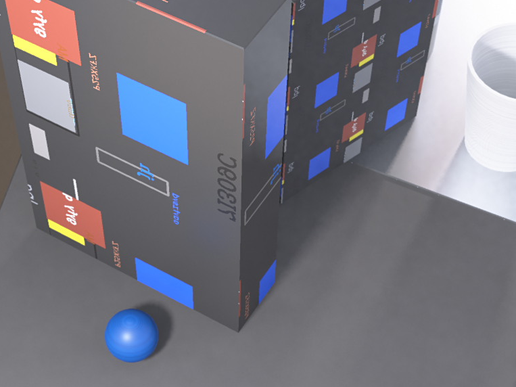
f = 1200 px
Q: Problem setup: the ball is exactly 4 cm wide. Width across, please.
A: 4 cm
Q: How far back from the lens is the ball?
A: 90 cm
